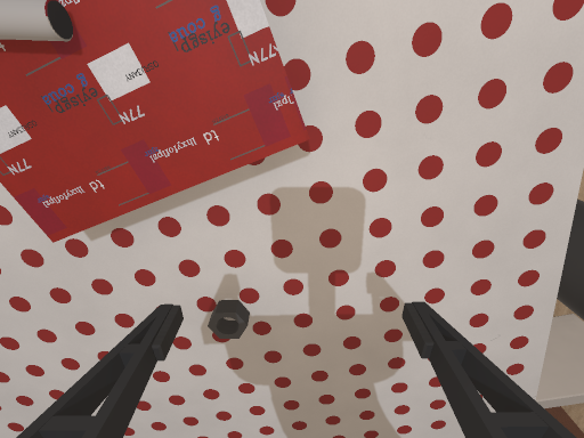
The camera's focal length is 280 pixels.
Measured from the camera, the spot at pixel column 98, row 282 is 155 mm away.
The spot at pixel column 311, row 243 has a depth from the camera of 146 mm.
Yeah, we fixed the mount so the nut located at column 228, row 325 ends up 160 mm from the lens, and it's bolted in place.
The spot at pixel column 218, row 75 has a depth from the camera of 92 mm.
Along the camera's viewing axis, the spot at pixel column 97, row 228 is 137 mm out.
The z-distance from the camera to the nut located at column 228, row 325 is 160 mm.
